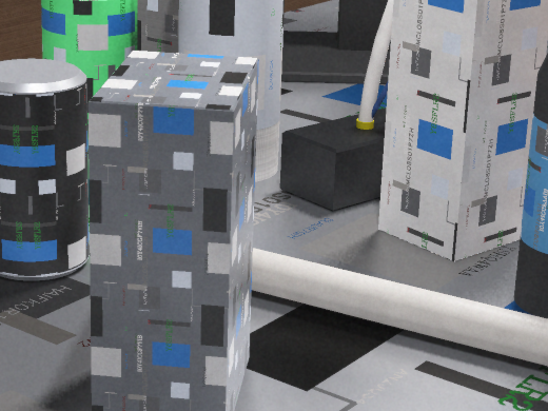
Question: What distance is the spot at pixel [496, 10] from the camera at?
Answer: 81.9 cm

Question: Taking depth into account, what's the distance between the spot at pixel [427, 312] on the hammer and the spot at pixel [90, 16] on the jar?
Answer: 45.3 cm

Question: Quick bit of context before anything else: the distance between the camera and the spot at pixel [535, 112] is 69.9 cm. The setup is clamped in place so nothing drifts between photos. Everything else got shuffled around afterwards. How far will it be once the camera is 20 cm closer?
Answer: 49.9 cm

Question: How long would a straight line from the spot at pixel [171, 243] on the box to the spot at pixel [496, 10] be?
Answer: 28.2 cm

